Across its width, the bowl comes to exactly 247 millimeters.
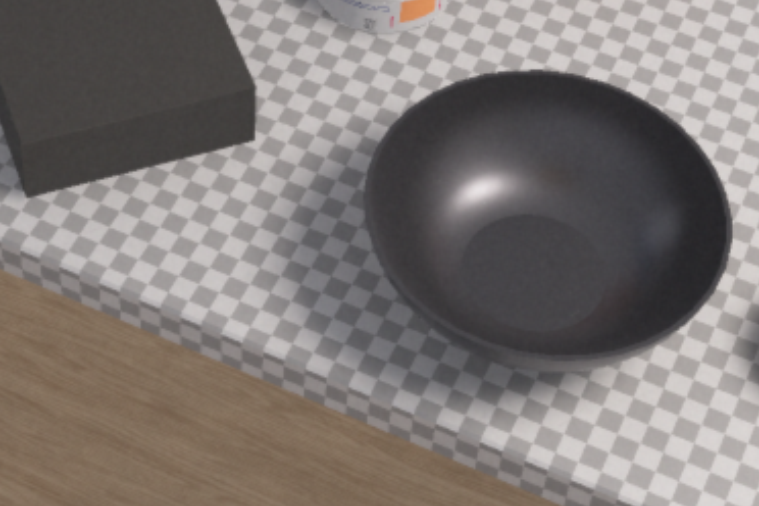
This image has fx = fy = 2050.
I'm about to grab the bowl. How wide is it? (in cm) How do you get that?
Physical size = 24.7 cm (your figure)
There's nothing to calculate: the width is 24.7 cm.
